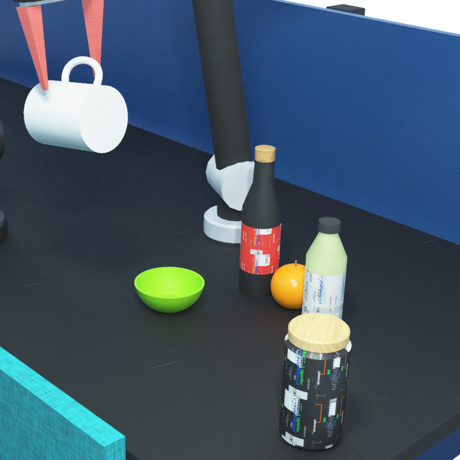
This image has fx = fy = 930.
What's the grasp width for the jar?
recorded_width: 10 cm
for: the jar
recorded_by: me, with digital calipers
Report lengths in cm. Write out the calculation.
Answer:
Actual span = 10.0 cm (from the question)
There's nothing to calculate: the width is 10.0 cm.
